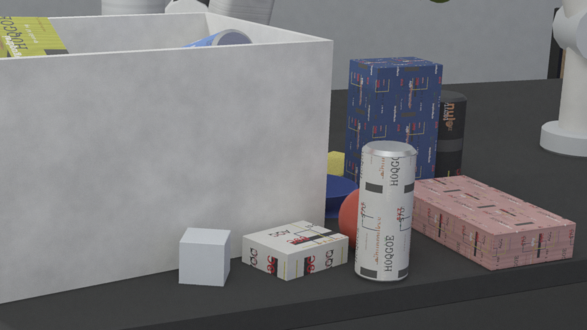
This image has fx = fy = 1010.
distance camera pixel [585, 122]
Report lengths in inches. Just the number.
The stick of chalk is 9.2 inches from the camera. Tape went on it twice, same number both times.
60.2
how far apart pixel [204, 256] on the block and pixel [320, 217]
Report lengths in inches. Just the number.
7.1
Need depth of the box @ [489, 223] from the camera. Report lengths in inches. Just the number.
41.7
